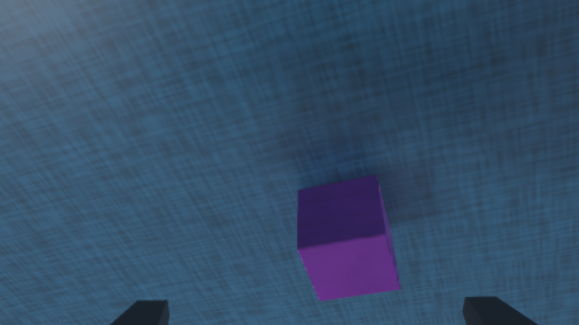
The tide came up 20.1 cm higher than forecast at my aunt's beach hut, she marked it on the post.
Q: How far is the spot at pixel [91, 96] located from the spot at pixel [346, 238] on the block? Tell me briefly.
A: roughly 7.6 cm
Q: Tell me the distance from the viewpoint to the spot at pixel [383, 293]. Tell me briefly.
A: Approximately 18.4 cm.
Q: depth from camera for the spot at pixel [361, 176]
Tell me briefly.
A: Estimated at 14.9 cm.
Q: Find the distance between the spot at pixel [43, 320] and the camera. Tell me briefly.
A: Depth: 20.1 cm.
